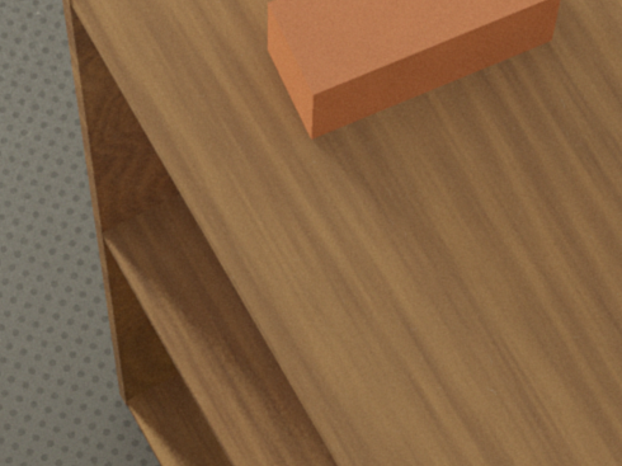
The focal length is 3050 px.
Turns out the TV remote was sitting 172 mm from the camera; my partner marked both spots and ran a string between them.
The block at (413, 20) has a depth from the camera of 1118 mm.
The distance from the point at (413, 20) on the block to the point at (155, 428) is 564 mm.
